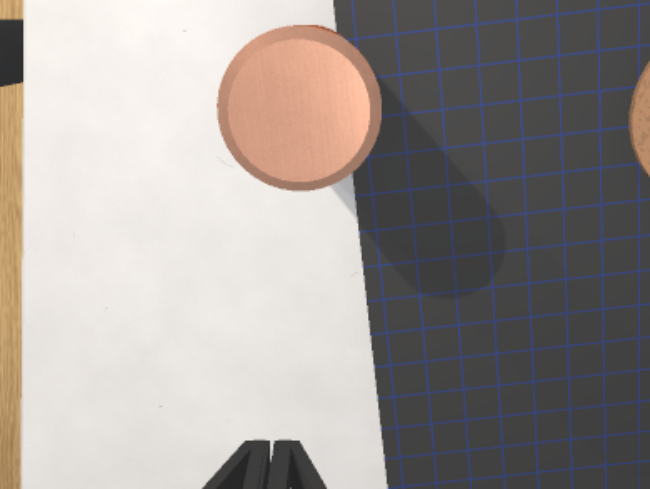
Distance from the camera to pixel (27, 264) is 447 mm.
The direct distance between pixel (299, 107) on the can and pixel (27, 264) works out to 273 mm.
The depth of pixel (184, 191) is 431 mm.
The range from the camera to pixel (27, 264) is 447 mm.
